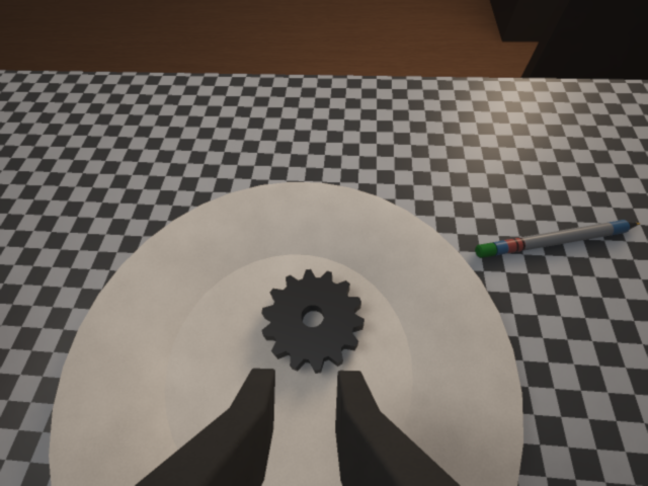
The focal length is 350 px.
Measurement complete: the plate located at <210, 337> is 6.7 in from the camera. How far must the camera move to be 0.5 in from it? 6.2 in.
